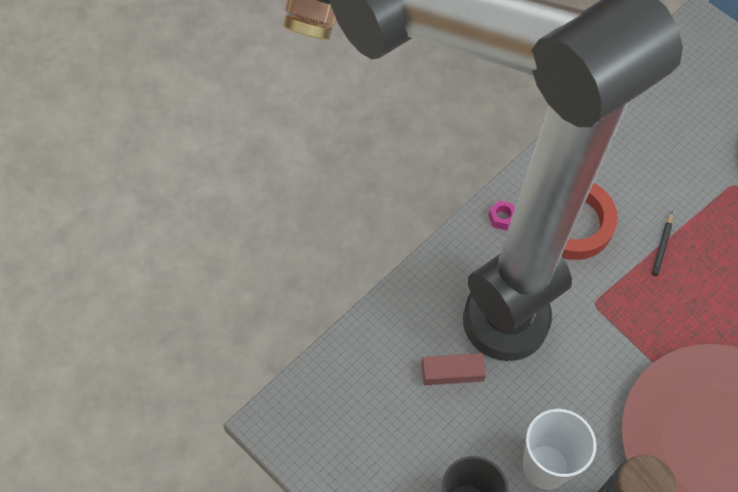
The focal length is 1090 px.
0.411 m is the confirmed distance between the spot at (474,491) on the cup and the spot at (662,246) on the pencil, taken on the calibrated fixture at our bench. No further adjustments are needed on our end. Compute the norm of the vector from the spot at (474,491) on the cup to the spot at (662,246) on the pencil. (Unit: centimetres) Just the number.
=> 41.1
